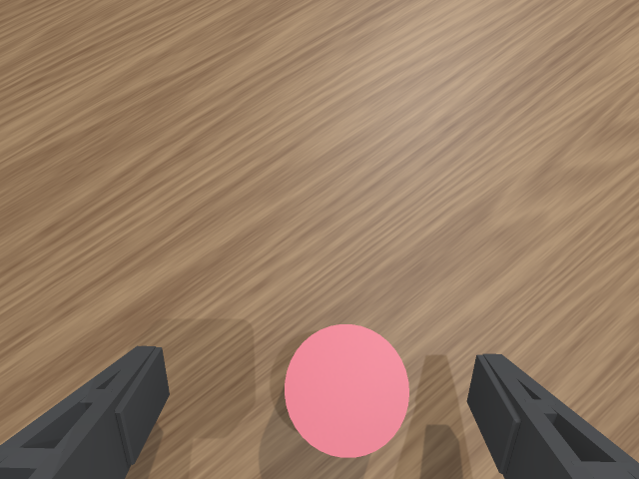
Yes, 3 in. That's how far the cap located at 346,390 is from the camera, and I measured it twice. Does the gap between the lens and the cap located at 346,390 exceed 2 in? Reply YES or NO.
YES
